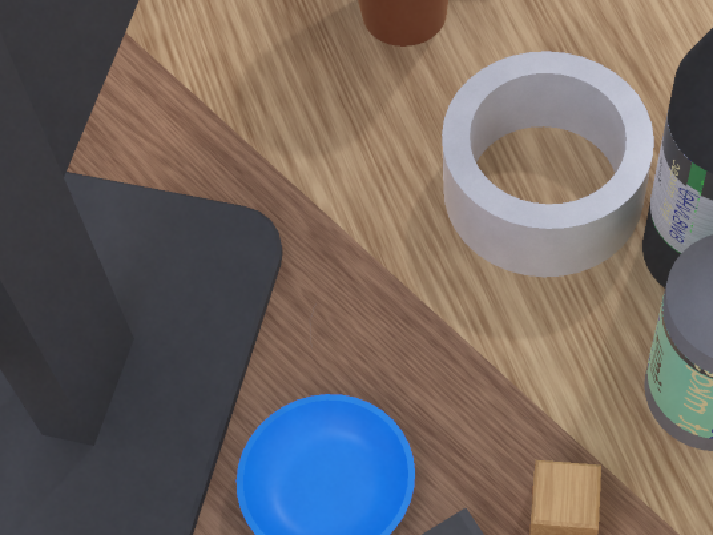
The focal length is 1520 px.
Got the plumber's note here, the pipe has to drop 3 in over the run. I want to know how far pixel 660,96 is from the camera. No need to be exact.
About 31 in.
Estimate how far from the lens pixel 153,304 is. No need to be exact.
About 29 in from the camera.
